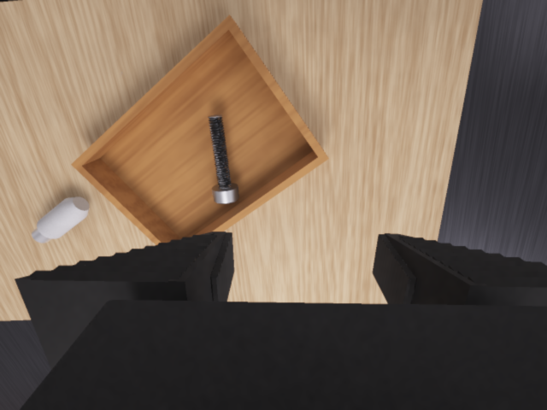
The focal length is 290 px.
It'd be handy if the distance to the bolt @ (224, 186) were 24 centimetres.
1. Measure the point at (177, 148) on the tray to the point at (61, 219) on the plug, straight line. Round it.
10 centimetres.
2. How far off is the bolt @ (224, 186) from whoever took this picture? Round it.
20 centimetres.
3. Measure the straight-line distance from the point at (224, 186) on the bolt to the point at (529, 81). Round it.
21 centimetres.
